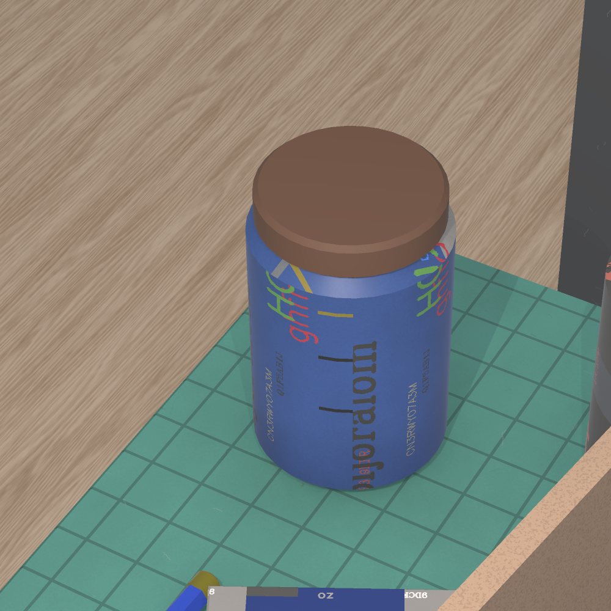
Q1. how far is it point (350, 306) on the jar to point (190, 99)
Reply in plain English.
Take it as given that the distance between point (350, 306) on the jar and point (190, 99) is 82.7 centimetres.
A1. The Euclidean distance from point (350, 306) on the jar to point (190, 99) measures 82.7 centimetres.

